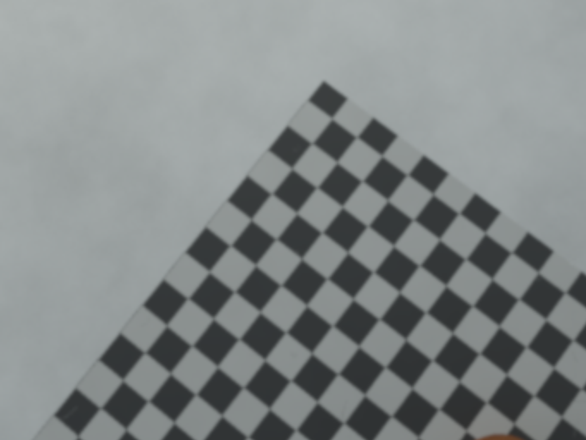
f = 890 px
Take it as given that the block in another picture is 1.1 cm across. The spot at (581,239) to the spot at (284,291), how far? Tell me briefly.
Just about 12.3 cm.
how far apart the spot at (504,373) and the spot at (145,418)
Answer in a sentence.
The distance is about 14.3 cm.
